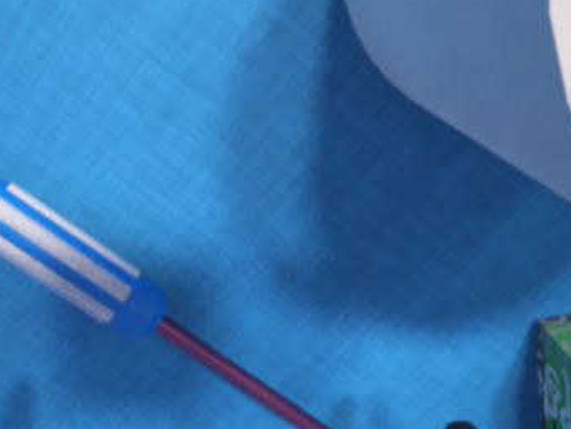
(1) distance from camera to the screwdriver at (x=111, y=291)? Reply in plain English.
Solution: Roughly 13.2 centimeters.
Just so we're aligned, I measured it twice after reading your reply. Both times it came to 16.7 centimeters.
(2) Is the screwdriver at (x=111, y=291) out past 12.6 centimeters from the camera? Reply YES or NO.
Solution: YES
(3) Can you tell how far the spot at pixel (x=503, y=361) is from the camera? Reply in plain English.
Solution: The depth is 20.4 centimeters.
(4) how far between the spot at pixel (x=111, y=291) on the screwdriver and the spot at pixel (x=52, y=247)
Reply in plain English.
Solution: I get 2 centimeters.
